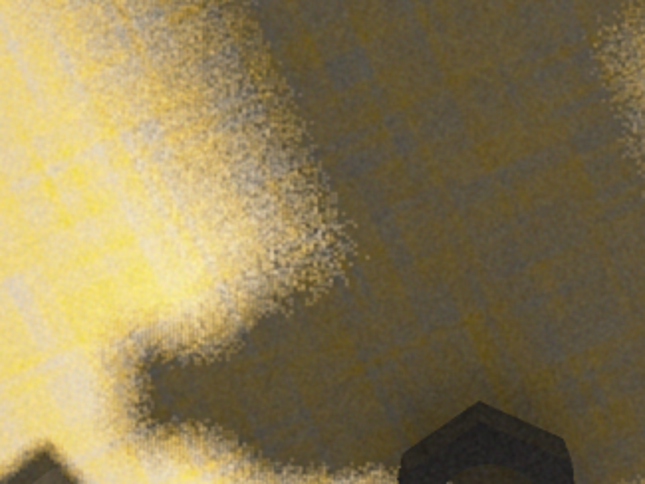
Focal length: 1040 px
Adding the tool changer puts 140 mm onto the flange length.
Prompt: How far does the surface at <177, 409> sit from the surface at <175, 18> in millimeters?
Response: 74 mm.

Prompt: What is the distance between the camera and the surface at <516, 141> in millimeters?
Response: 195 mm.

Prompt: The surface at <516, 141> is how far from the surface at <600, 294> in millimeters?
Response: 33 mm.

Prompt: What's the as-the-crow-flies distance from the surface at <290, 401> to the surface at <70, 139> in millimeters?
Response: 65 mm.

